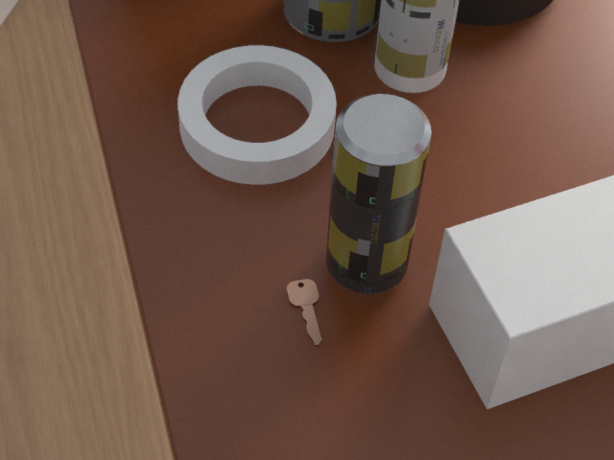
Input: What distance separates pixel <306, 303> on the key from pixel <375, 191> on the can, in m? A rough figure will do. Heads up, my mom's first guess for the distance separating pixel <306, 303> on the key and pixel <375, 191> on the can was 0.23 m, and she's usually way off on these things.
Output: Roughly 0.11 m in a straight line.
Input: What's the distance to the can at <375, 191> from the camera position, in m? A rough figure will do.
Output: Close to 0.64 m.
